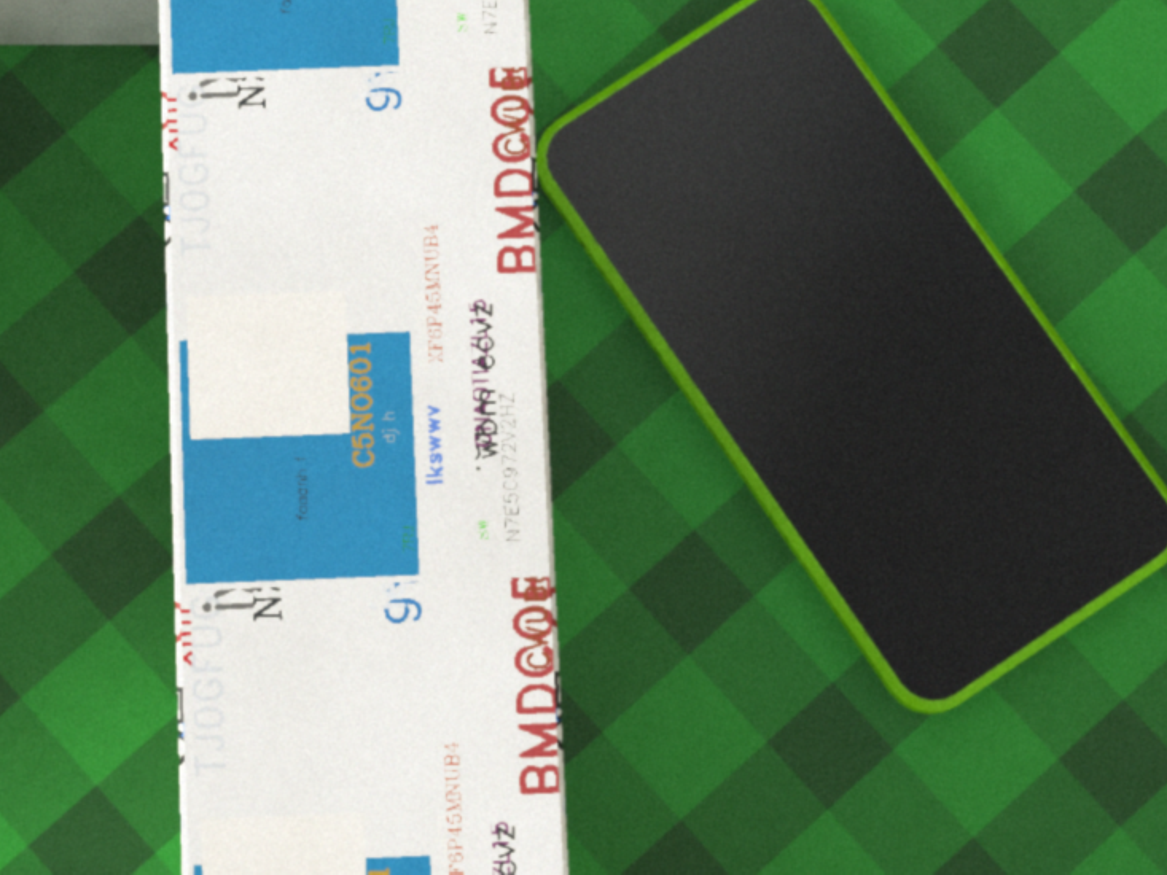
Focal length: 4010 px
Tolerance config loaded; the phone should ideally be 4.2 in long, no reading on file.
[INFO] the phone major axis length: 5.6 in.
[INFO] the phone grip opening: 2.7 in.
